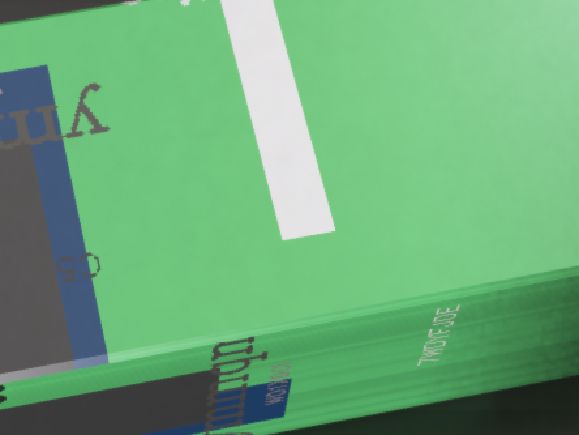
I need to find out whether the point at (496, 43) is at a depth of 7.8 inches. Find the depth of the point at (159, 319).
About 8.5 inches.

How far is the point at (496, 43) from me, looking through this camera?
The depth is 9.2 inches.

